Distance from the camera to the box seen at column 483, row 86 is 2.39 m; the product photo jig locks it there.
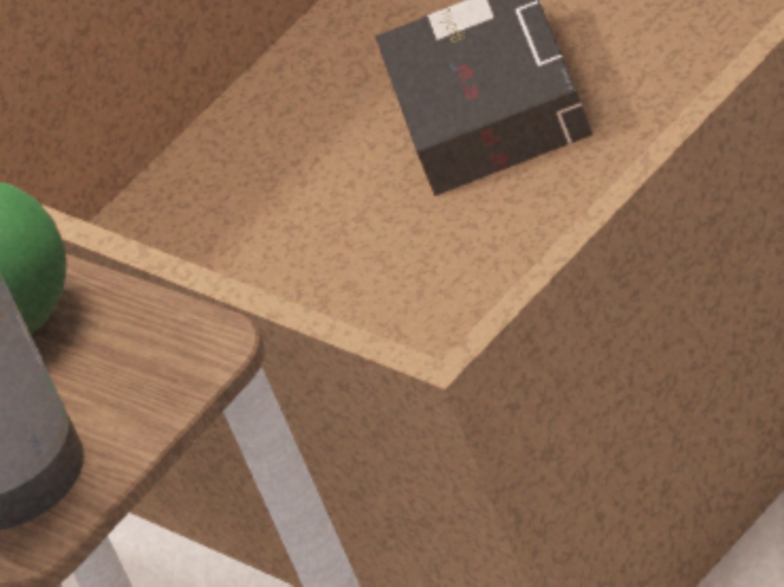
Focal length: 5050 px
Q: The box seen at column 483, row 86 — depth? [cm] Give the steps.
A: Distance from the camera = 239.0 cm (your figure)
No estimate is needed, so the answer is 239.0 cm.
